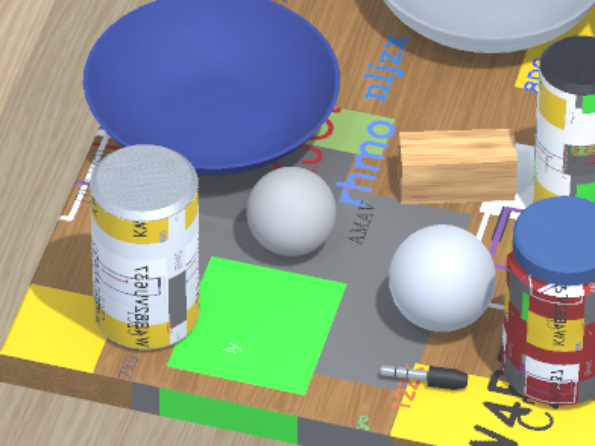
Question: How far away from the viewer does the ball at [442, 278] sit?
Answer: ~298 centimetres

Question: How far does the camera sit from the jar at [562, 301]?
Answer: ~291 centimetres

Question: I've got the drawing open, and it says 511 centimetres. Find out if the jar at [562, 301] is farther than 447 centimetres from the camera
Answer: yes

